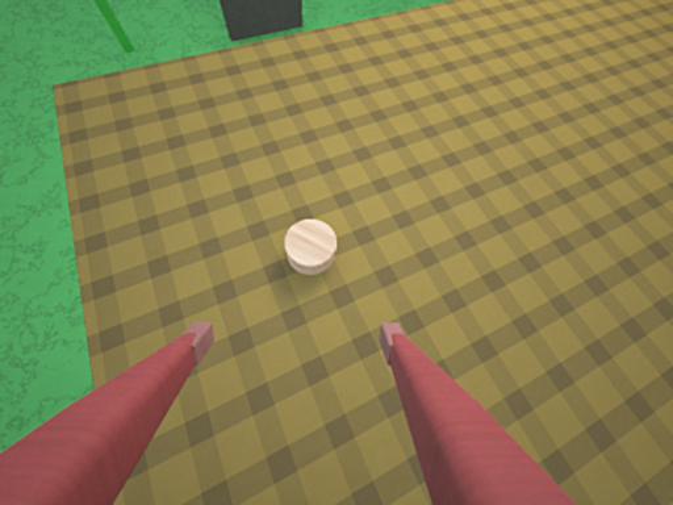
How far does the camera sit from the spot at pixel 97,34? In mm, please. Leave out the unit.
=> 1635
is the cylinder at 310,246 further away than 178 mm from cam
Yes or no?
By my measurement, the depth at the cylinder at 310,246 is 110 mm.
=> No
